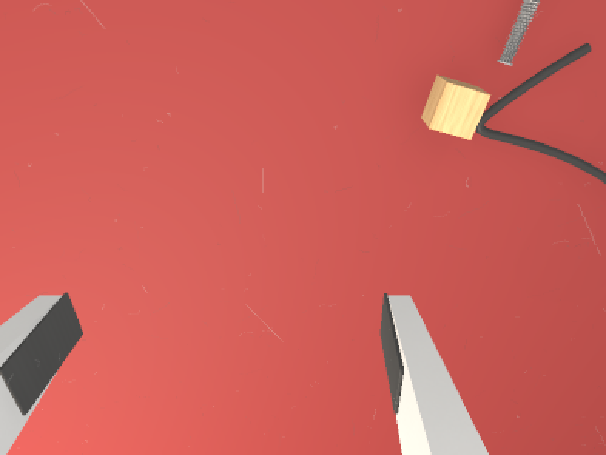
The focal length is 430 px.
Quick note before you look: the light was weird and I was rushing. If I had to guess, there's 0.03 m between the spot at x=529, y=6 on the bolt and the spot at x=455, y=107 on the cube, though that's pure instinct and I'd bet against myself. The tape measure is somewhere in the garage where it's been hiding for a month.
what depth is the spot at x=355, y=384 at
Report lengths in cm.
roughly 41.6 cm
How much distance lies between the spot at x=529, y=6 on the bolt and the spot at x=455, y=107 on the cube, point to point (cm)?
roughly 6.8 cm
